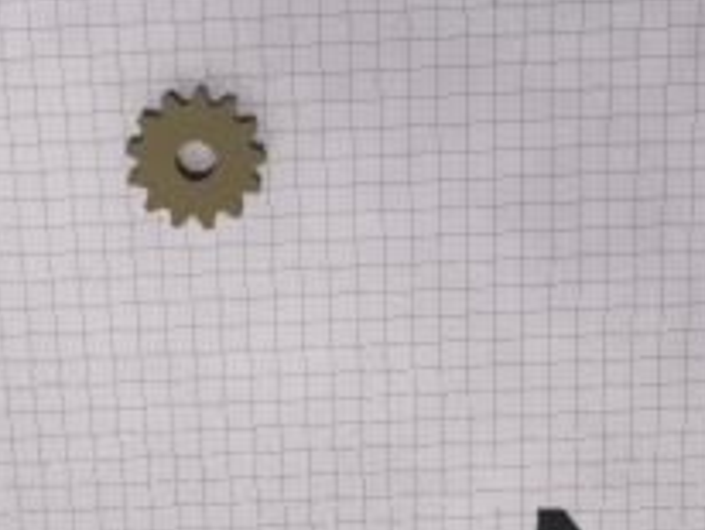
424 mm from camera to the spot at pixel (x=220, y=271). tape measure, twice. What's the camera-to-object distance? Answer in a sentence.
The spot at pixel (x=220, y=271) has a depth from the camera of 424 mm.
